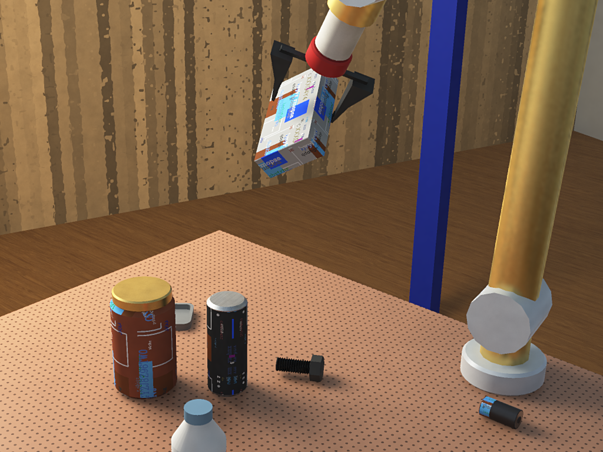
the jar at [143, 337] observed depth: 1198 mm
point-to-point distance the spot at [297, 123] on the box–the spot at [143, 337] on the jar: 364 mm
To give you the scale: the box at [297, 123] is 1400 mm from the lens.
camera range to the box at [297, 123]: 1400 mm
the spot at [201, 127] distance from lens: 4288 mm
